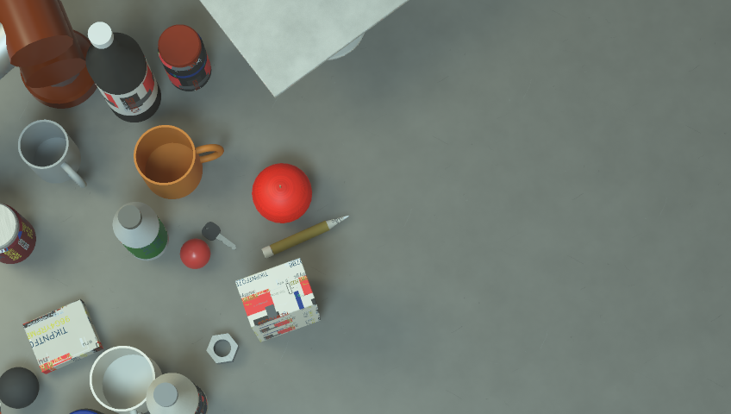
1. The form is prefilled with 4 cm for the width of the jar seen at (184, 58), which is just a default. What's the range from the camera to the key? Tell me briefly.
Measured from the camera, the key is 222 cm away.
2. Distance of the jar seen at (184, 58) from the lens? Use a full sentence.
The jar seen at (184, 58) has a depth from the camera of 214 cm.
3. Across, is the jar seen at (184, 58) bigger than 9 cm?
No.
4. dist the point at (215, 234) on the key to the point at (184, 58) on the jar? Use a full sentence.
From the point at (215, 234) on the key to the point at (184, 58) on the jar it is 26 cm.
